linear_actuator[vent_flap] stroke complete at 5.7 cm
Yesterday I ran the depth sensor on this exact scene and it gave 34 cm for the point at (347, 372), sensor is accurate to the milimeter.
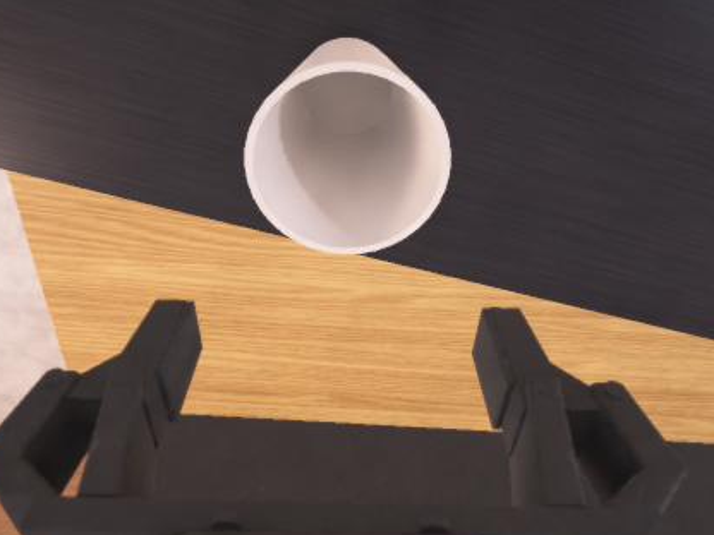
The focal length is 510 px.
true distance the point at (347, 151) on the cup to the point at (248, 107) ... 5 cm
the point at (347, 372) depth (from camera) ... 34 cm
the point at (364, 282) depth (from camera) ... 30 cm
